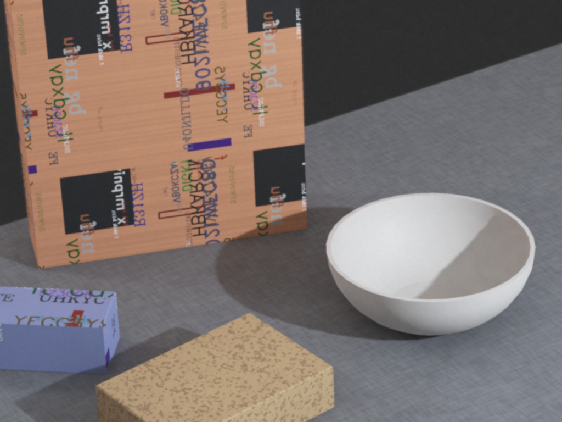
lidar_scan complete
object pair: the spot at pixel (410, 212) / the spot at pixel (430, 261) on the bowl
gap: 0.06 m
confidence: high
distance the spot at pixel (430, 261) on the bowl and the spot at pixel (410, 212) 0.06 m
